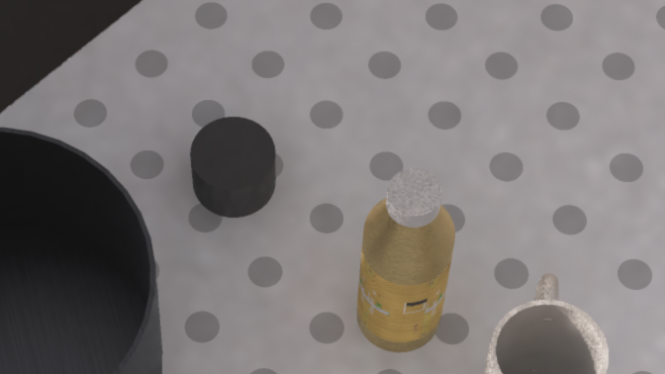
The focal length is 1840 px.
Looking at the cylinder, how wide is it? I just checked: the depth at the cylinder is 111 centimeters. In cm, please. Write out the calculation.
Depth = 111.0 cm (given)
Edge pixels: (191, 167), (275, 167)
Apparent size = 275 − 191 = 84 px
Physical size = depth × apparent size ÷ focal length = 111.0 × 84 ÷ 1840 = 5.1 cm
